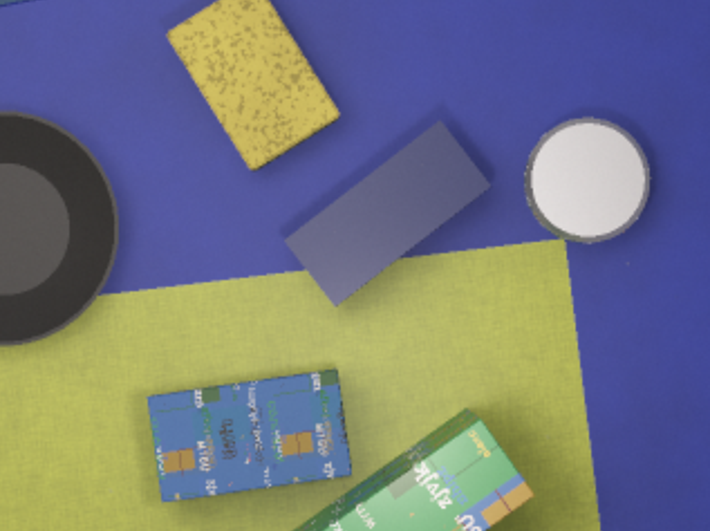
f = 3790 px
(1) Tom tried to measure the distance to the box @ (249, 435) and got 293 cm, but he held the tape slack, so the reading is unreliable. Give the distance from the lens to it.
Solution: Approx. 254 cm.
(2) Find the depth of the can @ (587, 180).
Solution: Approx. 258 cm.
